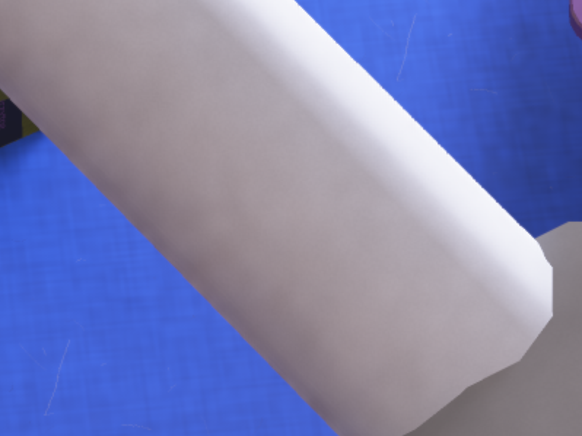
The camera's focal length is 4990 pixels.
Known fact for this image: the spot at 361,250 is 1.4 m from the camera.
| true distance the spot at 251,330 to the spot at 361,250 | 0.05 m |
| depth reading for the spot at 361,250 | 1.4 m |
